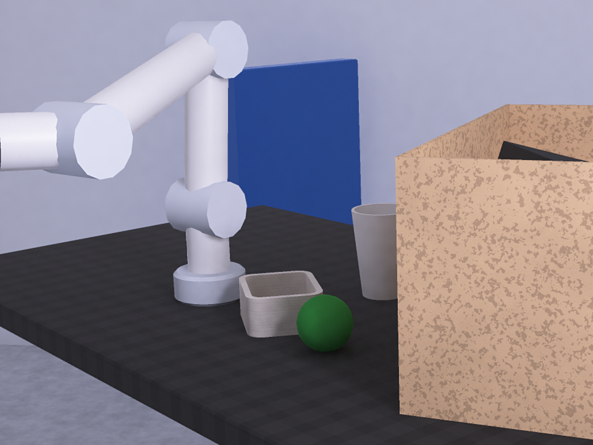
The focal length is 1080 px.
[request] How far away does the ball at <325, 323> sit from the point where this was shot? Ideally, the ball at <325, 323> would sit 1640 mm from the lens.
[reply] 1048 mm.
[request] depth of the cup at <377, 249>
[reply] 1229 mm.
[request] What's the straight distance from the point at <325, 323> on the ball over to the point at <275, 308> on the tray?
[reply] 93 mm.
